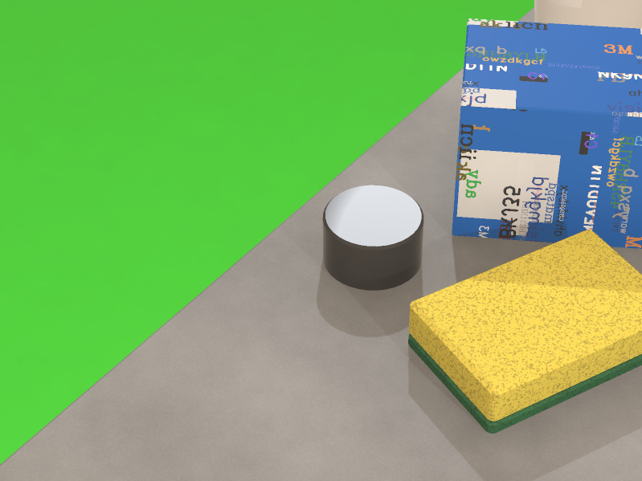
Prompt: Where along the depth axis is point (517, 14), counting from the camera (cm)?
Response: Point (517, 14) sits about 254.2 cm away.

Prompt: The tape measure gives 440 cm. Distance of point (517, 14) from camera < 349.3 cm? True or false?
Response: False

